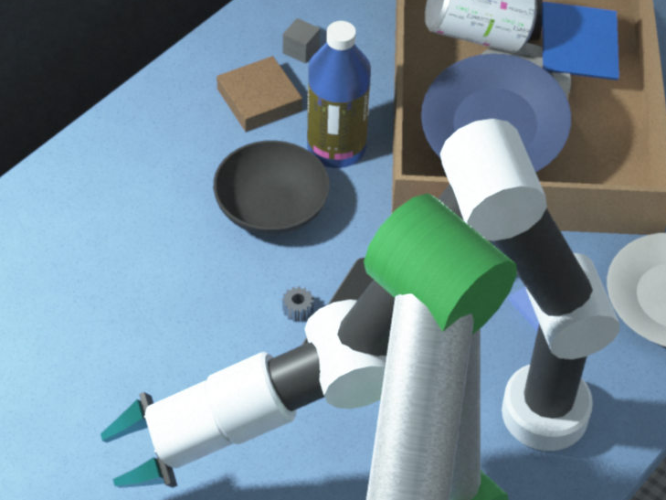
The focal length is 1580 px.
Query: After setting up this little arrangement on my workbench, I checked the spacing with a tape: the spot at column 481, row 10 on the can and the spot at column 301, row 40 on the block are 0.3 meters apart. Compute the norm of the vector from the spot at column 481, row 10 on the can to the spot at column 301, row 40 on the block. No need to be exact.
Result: 0.3 meters
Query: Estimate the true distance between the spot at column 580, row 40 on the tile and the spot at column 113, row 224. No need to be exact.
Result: ~0.8 meters
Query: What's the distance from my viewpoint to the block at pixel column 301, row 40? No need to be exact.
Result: ~2.5 meters
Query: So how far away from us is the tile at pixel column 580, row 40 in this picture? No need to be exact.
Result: ~2.4 meters
